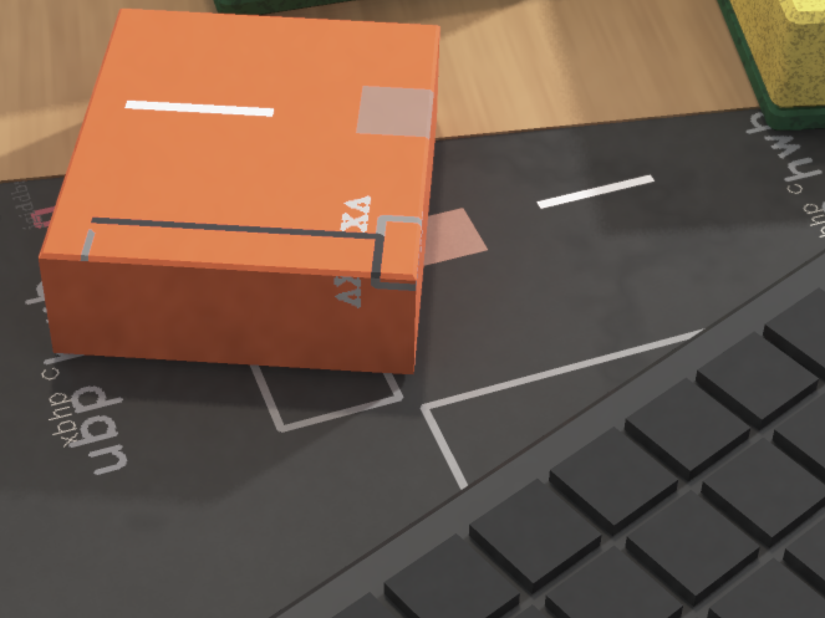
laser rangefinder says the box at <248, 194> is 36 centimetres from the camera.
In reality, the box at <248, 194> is 7.3 centimetres wide.
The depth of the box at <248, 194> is 36 centimetres.
